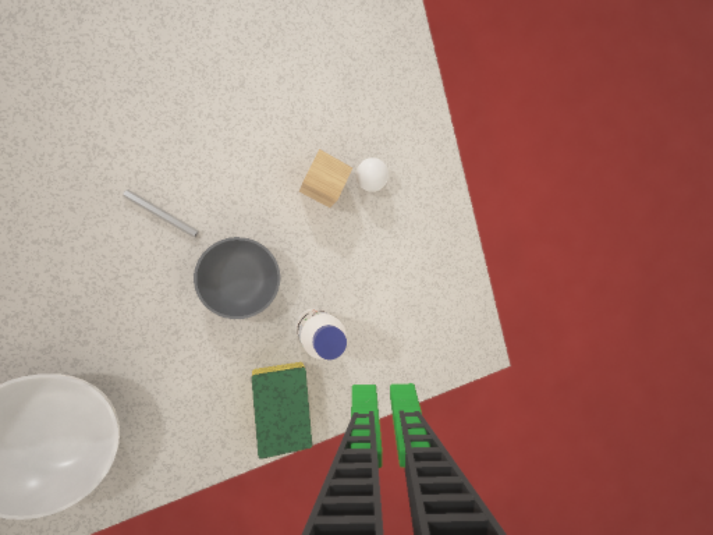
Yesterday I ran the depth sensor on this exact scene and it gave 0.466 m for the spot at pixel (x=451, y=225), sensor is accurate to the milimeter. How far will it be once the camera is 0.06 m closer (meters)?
0.406 m

